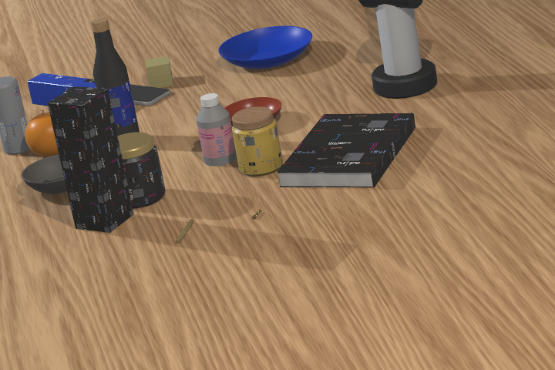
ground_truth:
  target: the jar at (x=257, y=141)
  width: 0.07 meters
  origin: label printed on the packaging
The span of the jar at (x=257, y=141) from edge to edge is 0.07 meters.
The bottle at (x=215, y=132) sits 2.96 meters from the camera.
